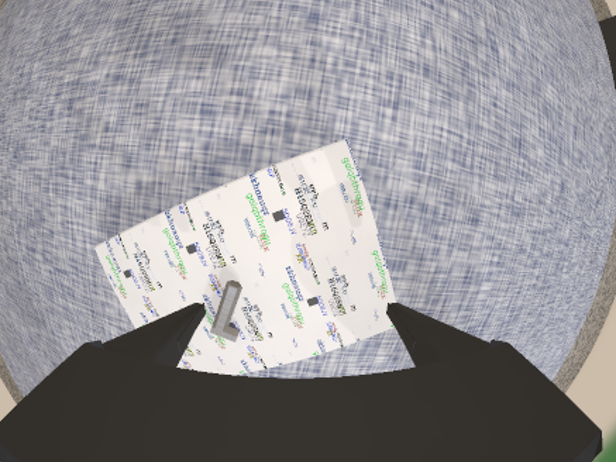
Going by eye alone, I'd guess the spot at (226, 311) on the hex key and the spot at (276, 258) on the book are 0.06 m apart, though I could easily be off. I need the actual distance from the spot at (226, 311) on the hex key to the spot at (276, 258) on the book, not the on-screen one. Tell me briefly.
0.042 m

